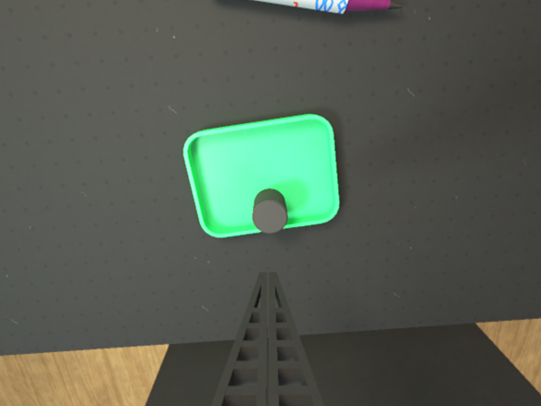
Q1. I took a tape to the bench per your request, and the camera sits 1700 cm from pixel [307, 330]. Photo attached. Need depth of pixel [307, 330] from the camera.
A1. Roughly 29.4 cm. The 1700 cm figure must have the wrong number or unit.

